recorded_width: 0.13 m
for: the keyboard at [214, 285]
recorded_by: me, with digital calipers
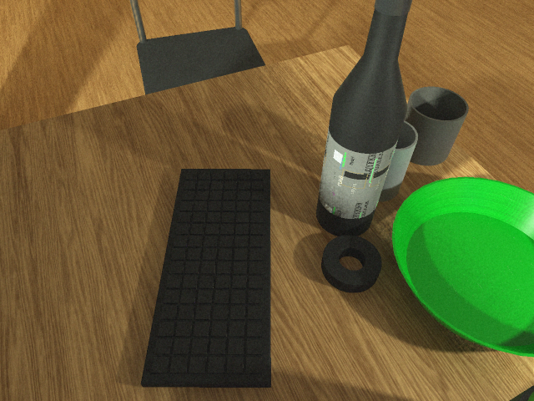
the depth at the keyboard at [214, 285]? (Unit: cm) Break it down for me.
Physical span ≈ 13.0 cm (given)
Opposite edges: (161, 278), (269, 278)
Span in the image = 269 - 161 = 108 px
Focal length ≈ 420 px
Depth = focal length * physical span / span in the image = 420 * 13.0 / 108 = 50.6 cm
